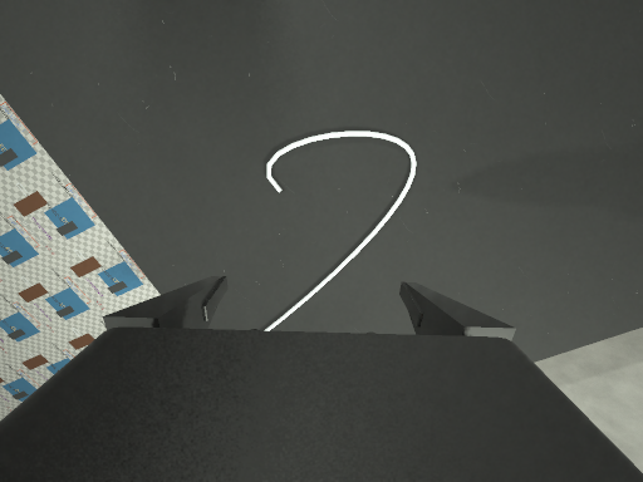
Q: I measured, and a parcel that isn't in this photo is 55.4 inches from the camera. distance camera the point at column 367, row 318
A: Approx. 15.8 inches
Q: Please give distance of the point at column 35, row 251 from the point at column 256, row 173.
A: Approx. 54.9 inches
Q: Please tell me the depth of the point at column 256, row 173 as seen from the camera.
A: Approx. 12.7 inches
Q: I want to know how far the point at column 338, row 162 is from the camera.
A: Approx. 12.6 inches
